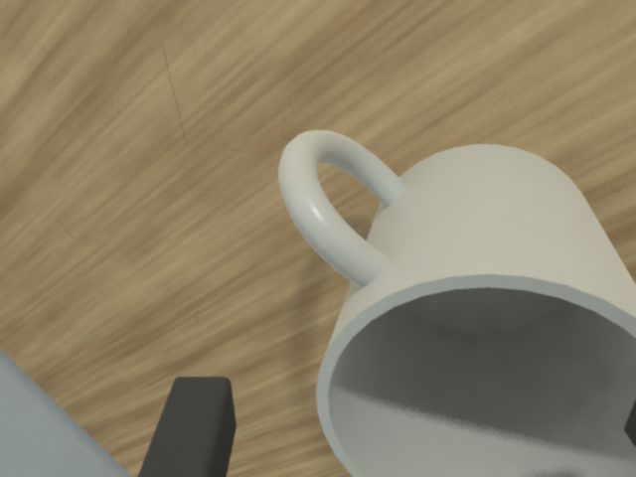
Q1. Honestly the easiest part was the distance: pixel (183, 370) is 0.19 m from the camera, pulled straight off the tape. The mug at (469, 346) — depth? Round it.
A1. 0.14 m

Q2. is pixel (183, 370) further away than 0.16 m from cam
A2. yes

